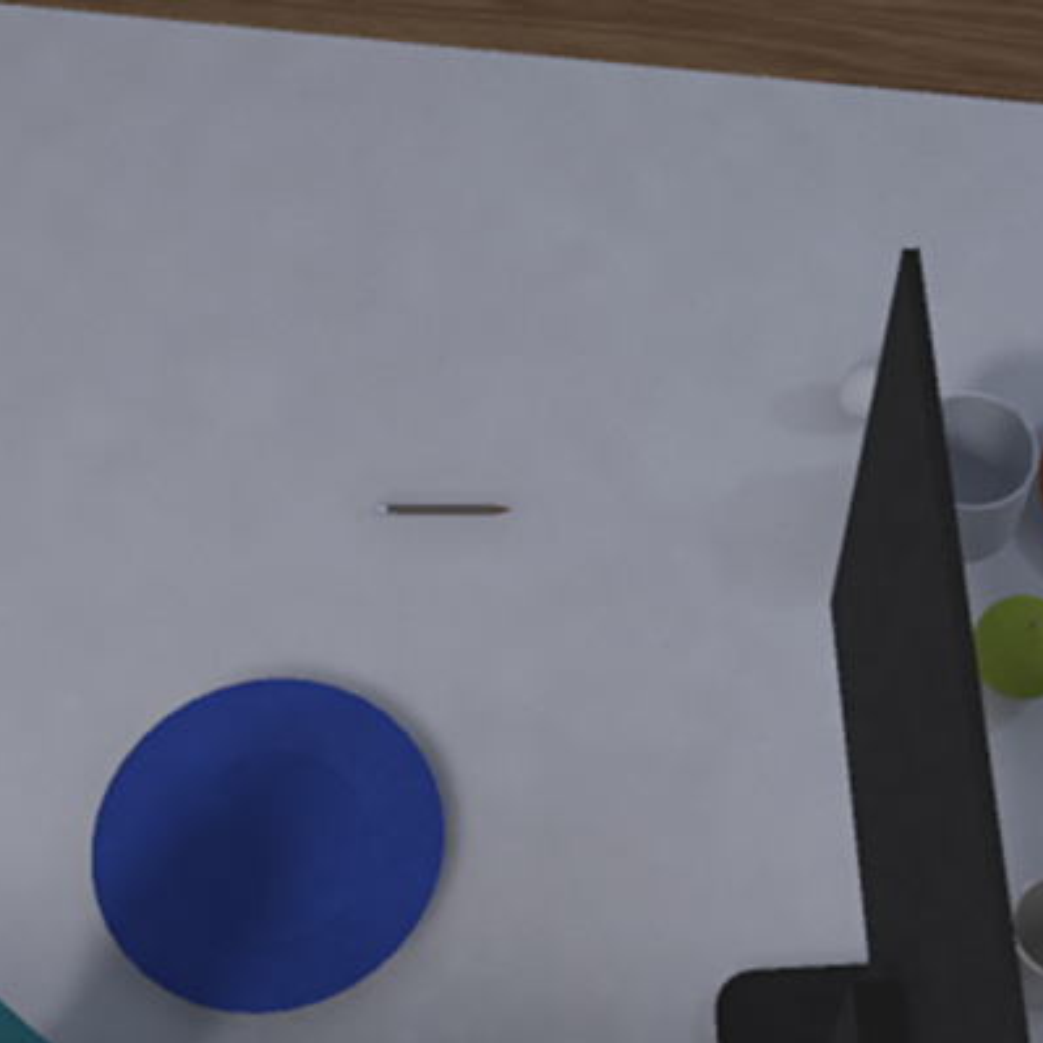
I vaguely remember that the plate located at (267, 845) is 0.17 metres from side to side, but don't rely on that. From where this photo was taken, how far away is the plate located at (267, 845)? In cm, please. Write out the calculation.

Real size ≈ 22.8 cm
Endpoints: (92, 845), (443, 845)
Size in the image = 443 - 92 = 351 px
Focal length ≈ 2020 px
Distance = focal length · real size / size in the image = 2020 · 22.8 / 351 = 131.2 cm
